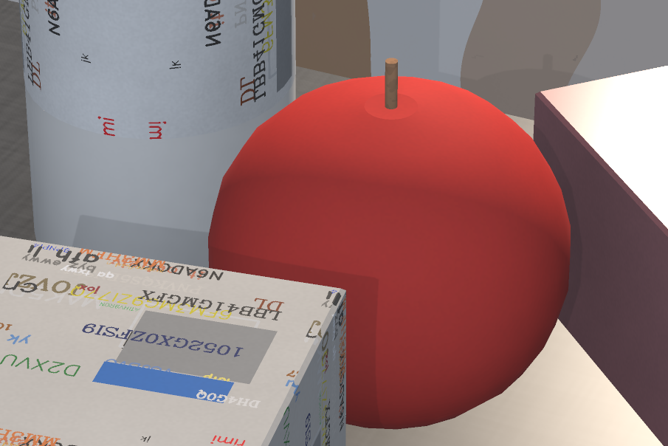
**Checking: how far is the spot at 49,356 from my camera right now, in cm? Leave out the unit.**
50.2

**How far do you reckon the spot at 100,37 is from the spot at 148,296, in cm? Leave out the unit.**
11.2

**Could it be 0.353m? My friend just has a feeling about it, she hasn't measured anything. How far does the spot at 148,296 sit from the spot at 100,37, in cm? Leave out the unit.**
11.2

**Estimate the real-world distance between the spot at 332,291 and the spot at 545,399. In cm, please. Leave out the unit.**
10.8

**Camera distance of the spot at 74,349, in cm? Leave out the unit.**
50.3

